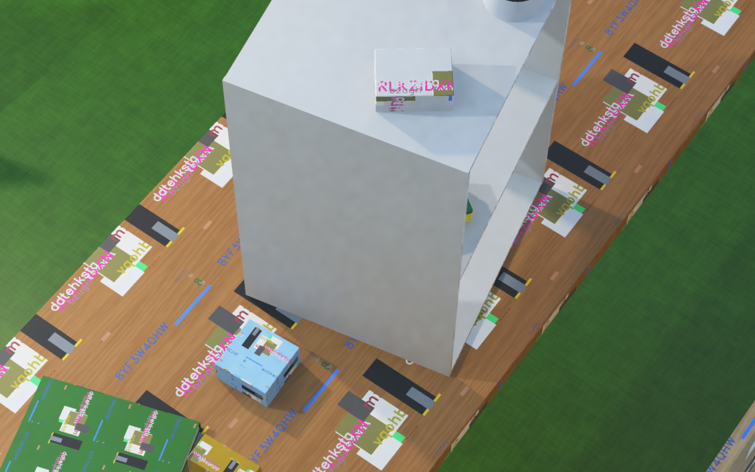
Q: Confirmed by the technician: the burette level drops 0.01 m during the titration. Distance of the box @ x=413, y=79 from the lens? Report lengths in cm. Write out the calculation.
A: True size ≈ 9.0 cm
Opposite edges: (375, 80), (452, 79)
Size in pixels = √((452 - 375)² + (80 - 79)²) = 77 px
Focal length ≈ 1830 px
Distance from the camera = focal length · true size / size in pixels = 1830 · 9.0 / 77 = 213.9 cm
